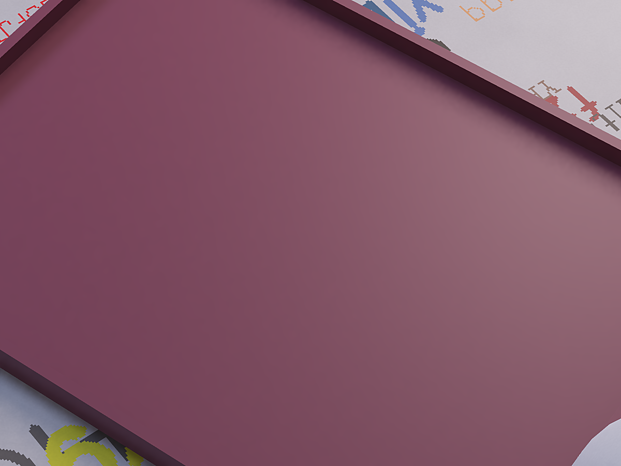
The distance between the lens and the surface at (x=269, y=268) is 64.7 centimetres.
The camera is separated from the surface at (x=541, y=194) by 66.7 centimetres.
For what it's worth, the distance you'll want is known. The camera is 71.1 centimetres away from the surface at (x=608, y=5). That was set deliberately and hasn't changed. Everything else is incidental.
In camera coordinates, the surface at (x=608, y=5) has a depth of 71.1 centimetres.
